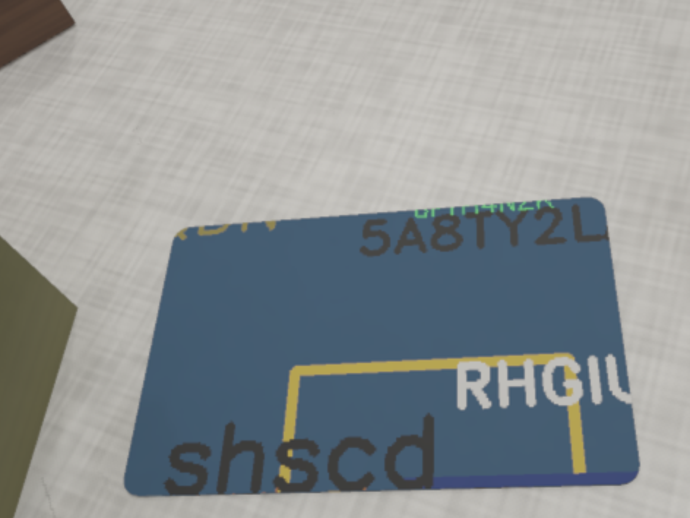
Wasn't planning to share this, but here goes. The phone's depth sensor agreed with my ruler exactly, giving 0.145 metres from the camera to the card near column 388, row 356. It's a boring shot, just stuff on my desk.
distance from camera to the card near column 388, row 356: 0.145 metres
